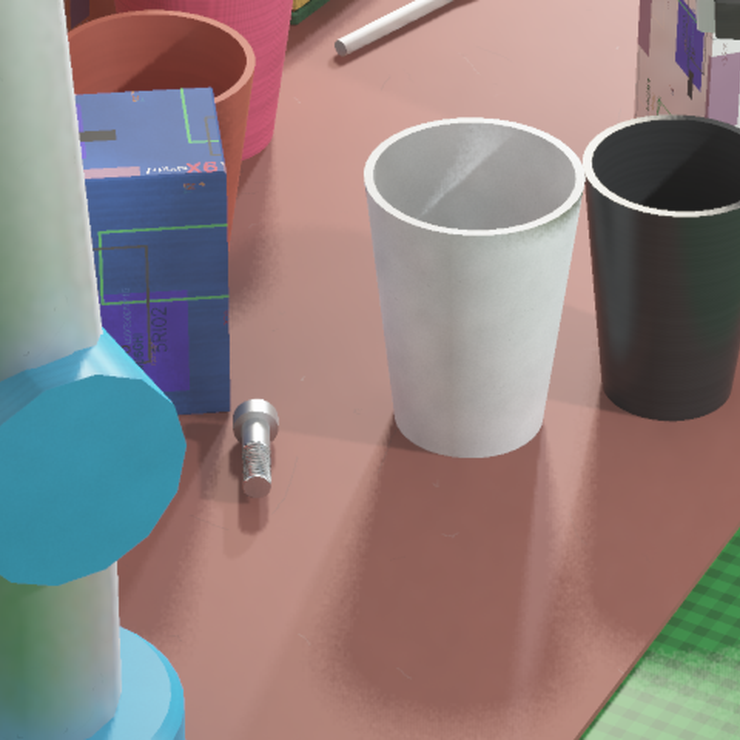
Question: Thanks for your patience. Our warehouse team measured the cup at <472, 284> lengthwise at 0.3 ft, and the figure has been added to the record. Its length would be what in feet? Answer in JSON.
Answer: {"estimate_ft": 0.3}

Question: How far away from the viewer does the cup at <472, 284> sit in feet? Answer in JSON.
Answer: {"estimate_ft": 3.6}

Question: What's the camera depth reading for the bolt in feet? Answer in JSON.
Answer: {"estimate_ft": 3.6}

